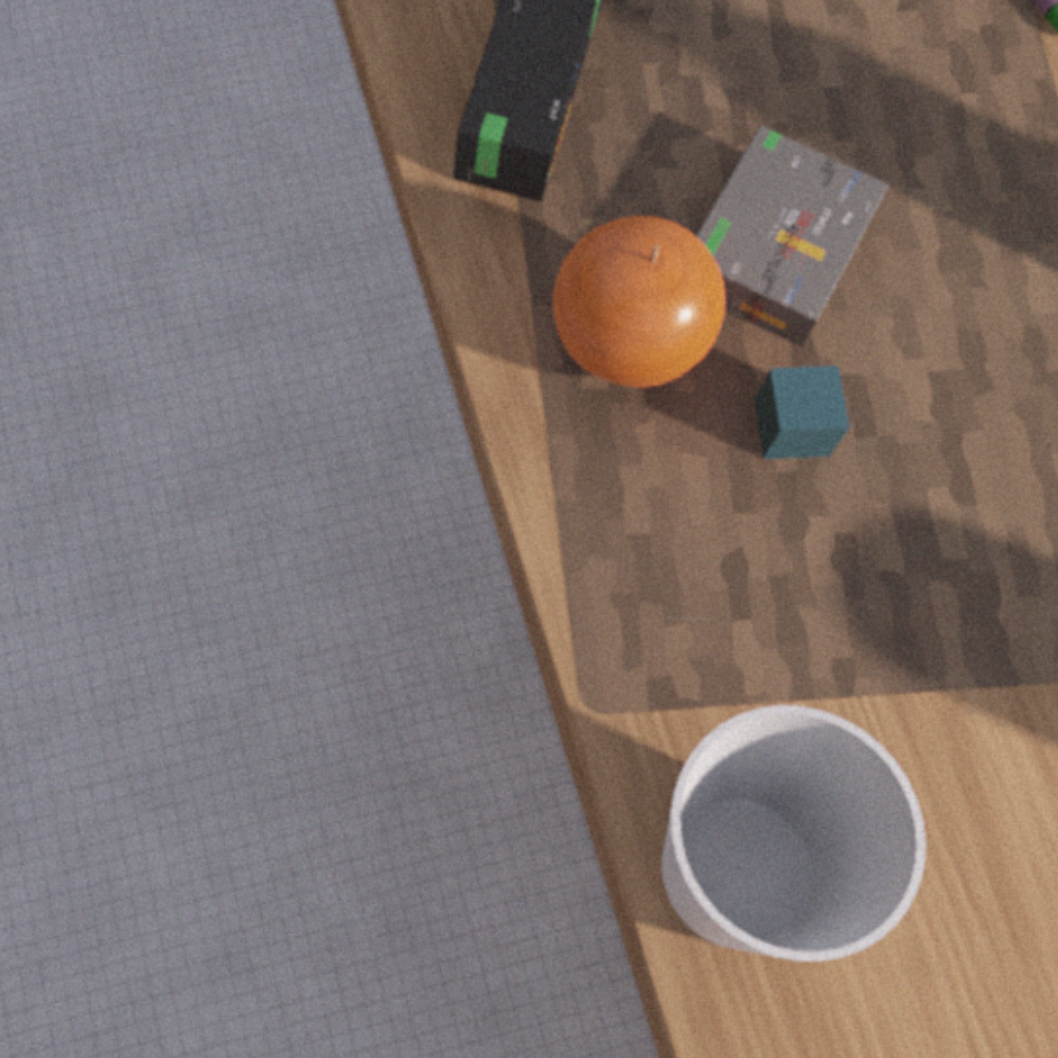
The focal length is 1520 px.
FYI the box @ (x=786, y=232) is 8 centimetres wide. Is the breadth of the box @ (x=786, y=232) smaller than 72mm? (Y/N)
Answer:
N
